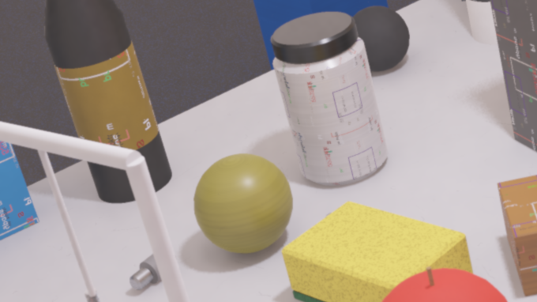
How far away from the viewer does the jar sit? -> 845 mm.
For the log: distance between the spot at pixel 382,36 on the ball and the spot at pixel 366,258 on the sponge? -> 343 mm.
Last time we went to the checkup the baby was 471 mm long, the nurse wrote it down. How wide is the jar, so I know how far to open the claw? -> 65 mm.
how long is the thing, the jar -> 124 mm.
